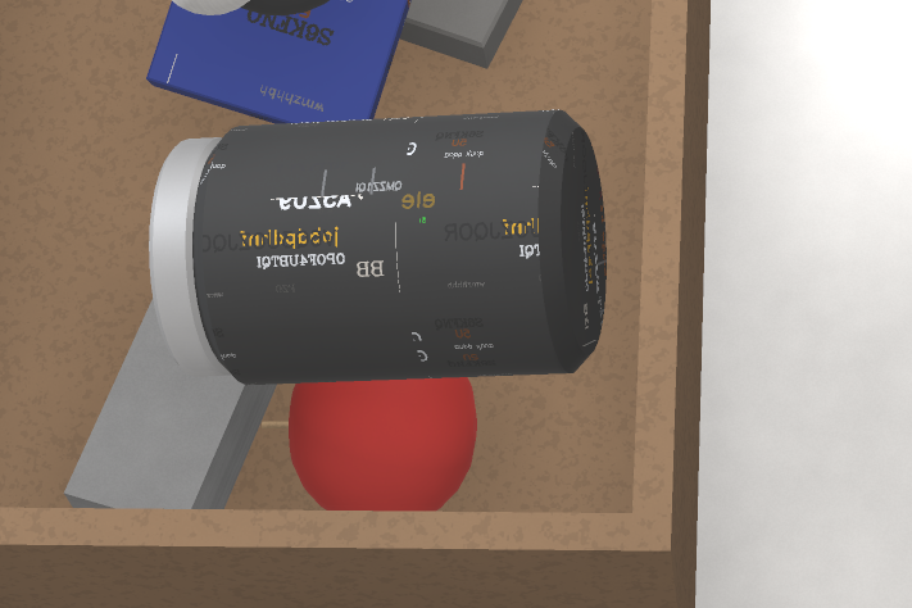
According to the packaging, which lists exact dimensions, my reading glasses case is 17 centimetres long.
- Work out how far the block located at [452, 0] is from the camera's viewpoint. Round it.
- 107 centimetres
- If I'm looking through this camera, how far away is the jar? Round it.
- 87 centimetres
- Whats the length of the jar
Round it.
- 15 centimetres
